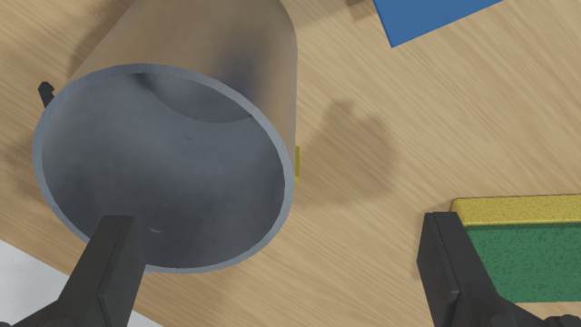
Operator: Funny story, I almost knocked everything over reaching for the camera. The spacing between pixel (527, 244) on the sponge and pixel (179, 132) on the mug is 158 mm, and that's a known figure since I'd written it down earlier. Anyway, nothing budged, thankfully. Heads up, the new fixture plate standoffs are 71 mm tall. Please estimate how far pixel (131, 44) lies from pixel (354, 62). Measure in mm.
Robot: I get 105 mm.
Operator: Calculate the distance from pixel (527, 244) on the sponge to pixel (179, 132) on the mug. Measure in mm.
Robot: No need to estimate: it's 158 mm.
